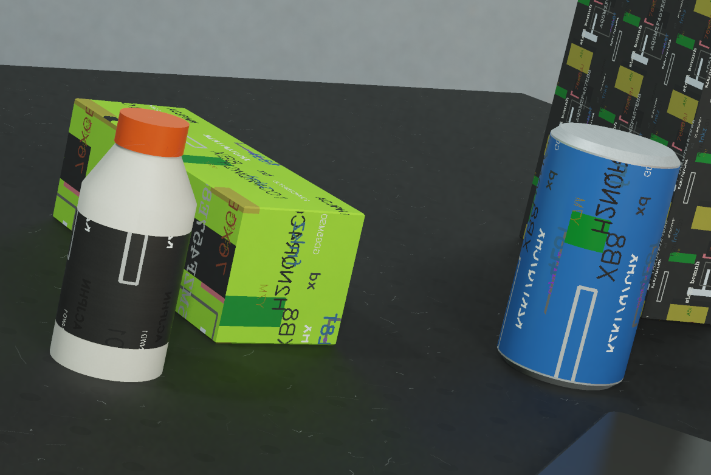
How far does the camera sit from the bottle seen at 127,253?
That's 0.818 m.
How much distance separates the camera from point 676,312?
1.137 m from the camera.
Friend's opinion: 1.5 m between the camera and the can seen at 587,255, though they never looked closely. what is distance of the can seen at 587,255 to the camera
The camera is 0.947 m from the can seen at 587,255.
